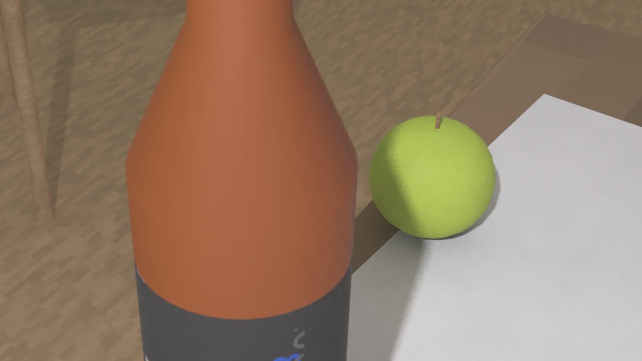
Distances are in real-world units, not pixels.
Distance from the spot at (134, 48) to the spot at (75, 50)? 122 mm
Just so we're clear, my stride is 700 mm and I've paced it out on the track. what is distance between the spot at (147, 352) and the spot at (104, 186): 1441 mm
